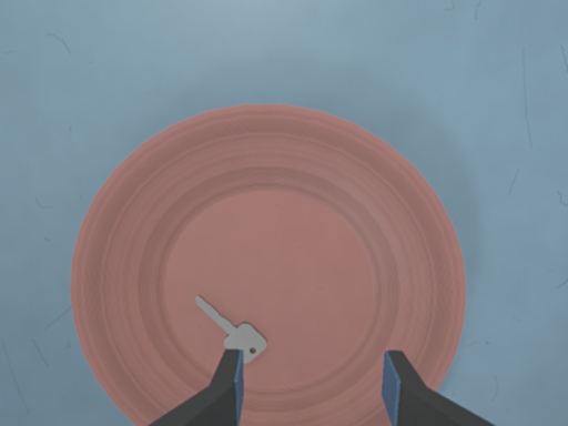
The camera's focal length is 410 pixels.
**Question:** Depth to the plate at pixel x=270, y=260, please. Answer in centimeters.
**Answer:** 23.5 centimeters

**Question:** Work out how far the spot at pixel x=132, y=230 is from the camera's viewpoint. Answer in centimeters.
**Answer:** 22.3 centimeters

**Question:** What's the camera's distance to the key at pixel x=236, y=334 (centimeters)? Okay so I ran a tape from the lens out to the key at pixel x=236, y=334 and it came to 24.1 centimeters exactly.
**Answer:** 24.1 centimeters

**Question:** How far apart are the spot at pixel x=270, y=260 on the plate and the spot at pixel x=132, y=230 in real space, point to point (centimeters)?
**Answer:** 7.8 centimeters

